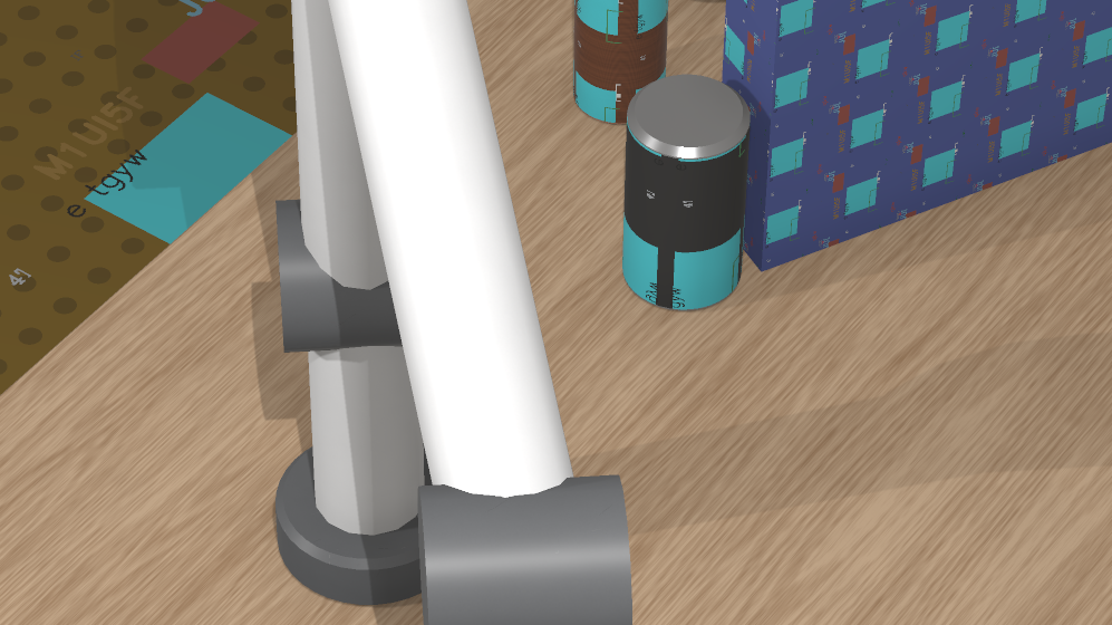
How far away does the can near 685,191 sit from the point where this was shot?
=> 2.23 m
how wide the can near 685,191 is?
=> 0.06 m
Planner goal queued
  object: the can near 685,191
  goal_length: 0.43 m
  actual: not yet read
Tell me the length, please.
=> 0.13 m
